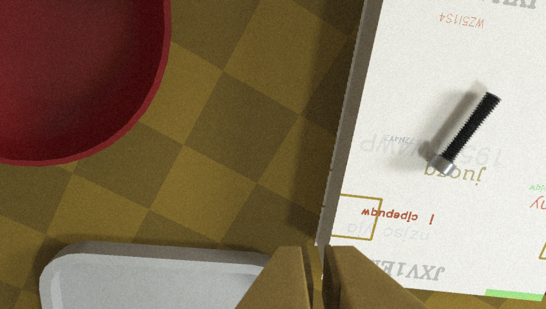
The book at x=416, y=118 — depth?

7 in

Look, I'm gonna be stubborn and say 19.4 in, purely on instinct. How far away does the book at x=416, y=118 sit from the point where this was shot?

7 in

